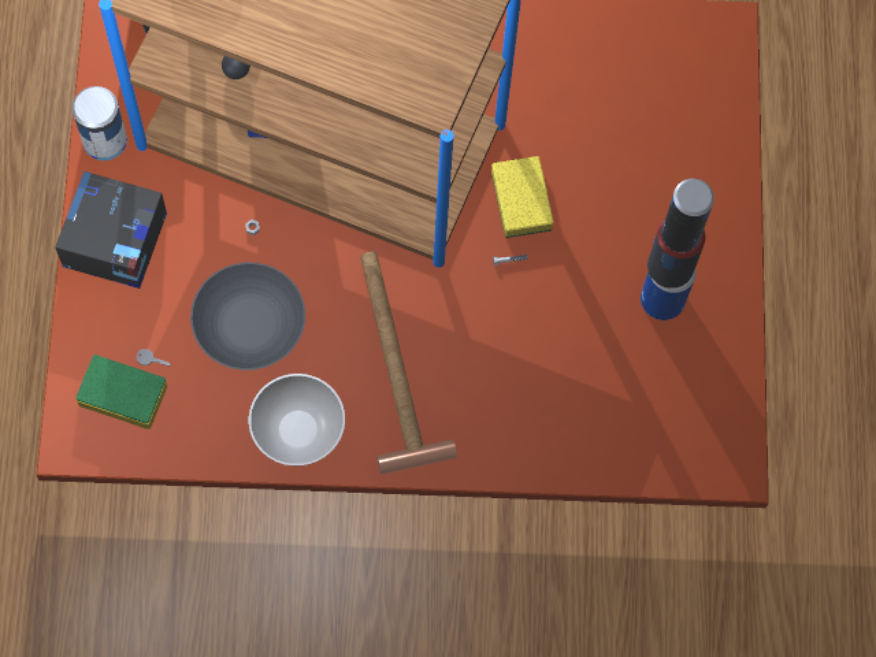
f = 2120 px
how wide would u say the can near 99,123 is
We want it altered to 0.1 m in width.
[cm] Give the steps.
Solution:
Depth ≈ 305.6 cm
Opposite edges: (78, 130), (121, 116)
Size in pixels = √((121 − 78)² + (130 − 116)²) = 45 px
Real size = depth × size in pixels ÷ focal length = 305.6 × 45 ÷ 2120 = 6.5 cm
